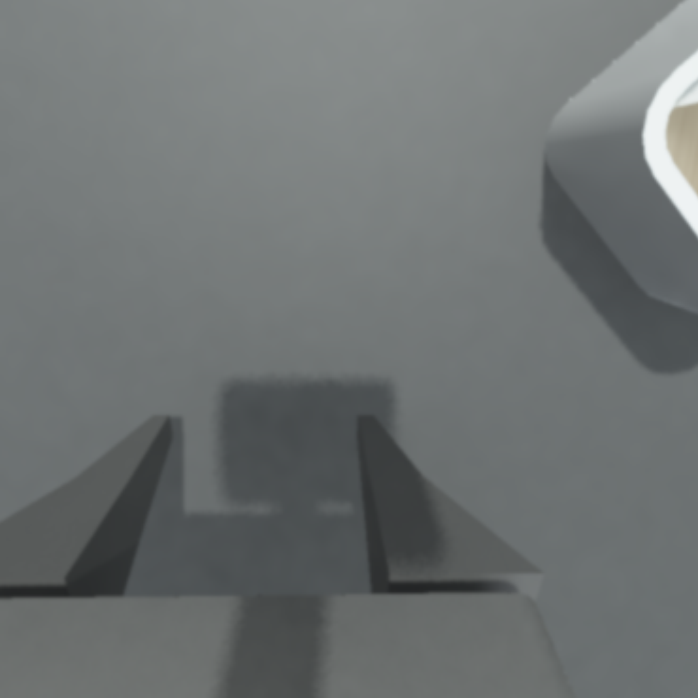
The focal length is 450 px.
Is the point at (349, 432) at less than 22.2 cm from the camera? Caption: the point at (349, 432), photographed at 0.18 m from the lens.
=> yep
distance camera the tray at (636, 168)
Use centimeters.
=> The depth is 10.7 cm.
